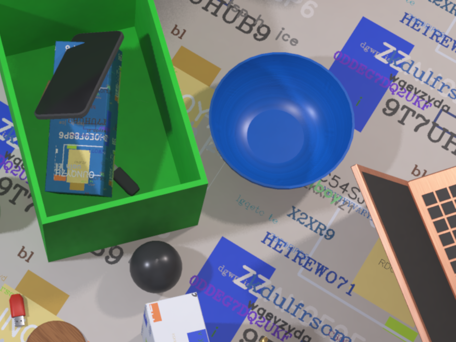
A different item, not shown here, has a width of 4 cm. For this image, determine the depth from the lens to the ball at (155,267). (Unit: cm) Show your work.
Real size: about 6.6 cm
Edges: (129, 267), (182, 267)
Apparent size = 182 - 129 = 53 px
Focal length: about 1260 px
Depth = focal length * real size / apparent size = 1260 * 6.6 / 53 = 156.9 cm
